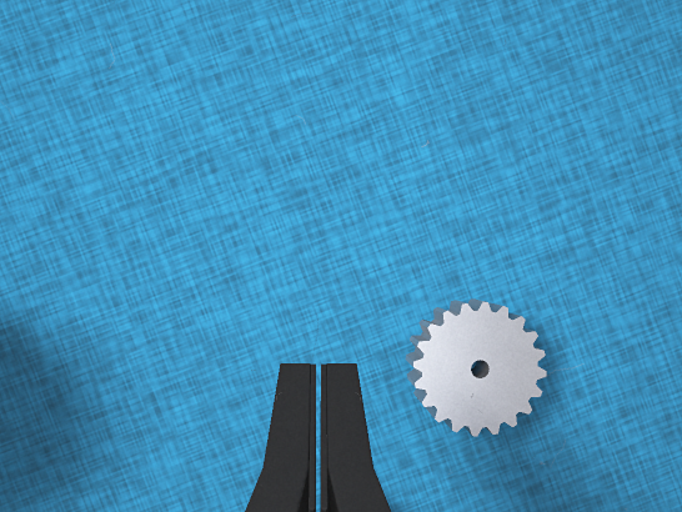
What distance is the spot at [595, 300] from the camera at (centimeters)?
25.3 centimeters, roughly.

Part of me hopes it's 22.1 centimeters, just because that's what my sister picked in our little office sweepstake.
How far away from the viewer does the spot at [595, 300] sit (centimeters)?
Somewhere near 25.3 centimeters.

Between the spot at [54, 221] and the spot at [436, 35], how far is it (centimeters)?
Estimated: 16.1 centimeters.

